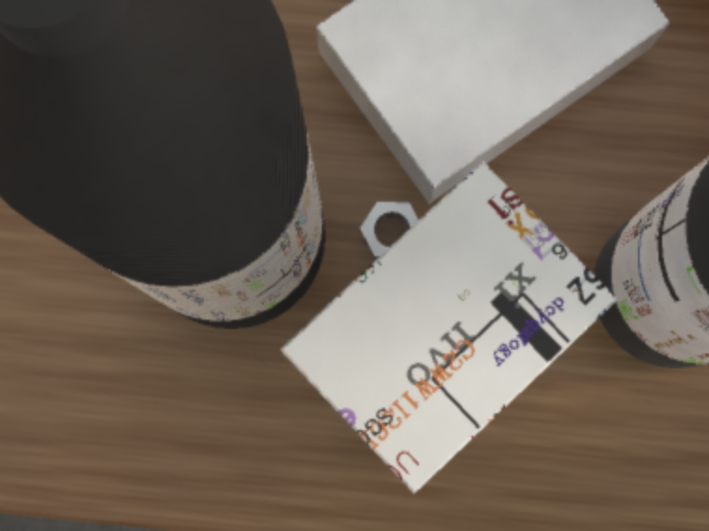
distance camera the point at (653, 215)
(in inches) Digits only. 16.4
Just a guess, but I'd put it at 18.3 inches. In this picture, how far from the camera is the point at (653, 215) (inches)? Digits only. 16.4
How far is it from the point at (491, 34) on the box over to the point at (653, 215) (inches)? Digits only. 5
